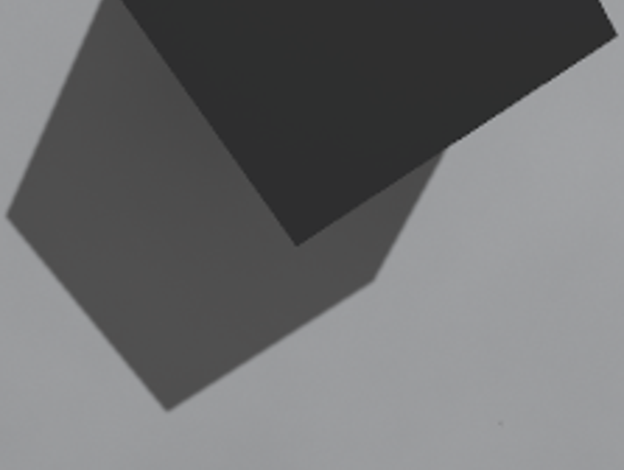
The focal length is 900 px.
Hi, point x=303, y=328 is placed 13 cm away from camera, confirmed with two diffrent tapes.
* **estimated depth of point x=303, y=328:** 13 cm.
